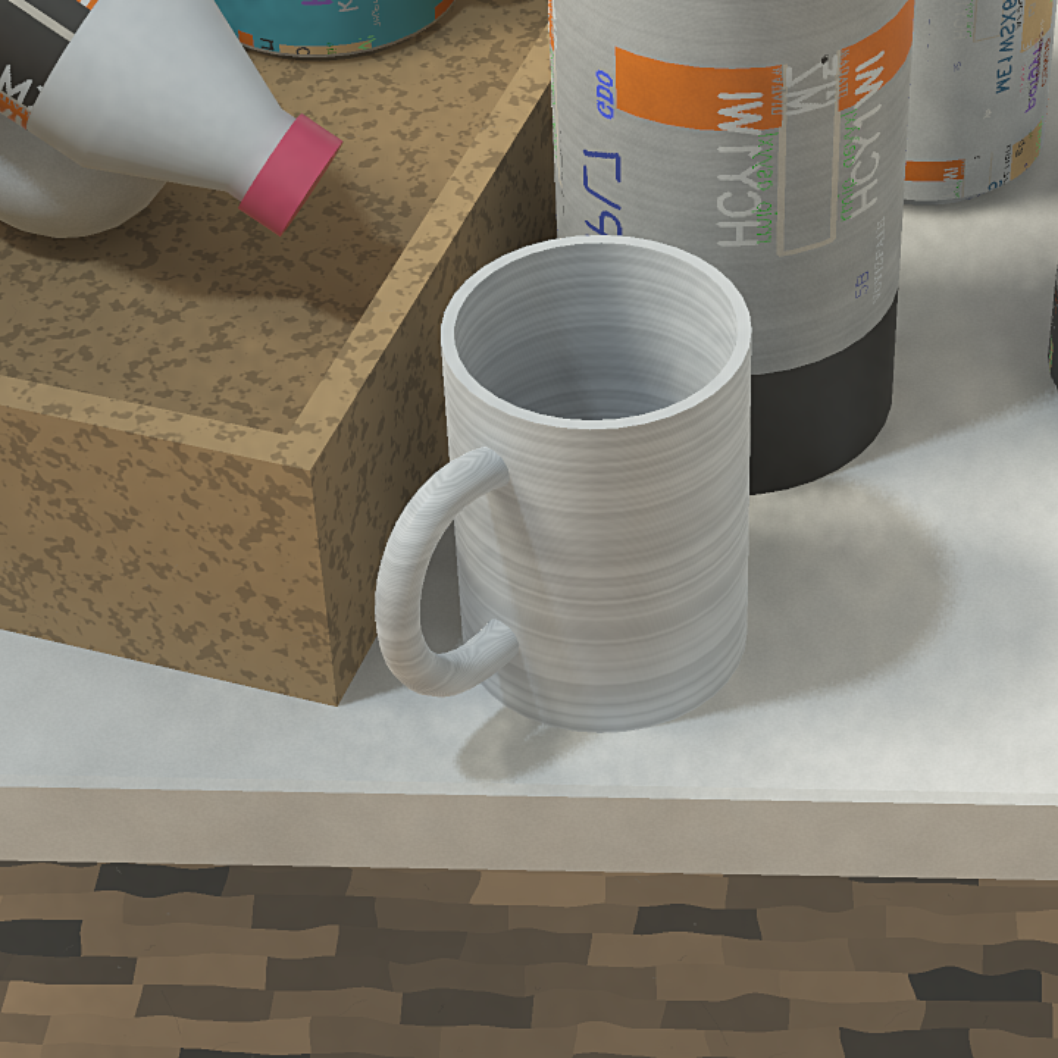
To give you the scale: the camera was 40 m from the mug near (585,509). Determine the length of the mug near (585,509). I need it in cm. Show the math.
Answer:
40 m can't be right, so I'll go by the picture.
Depth: about 70.9 cm
Opposite edges: (559, 727), (566, 238)
Apparent span = sqrt((566 - 559)^2 + (727 - 238)^2) = 489 px
Focal length: about 3030 px
Actual span = depth * apparent span / focal length = 70.9 * 489 / 3030 = 11.4 cm
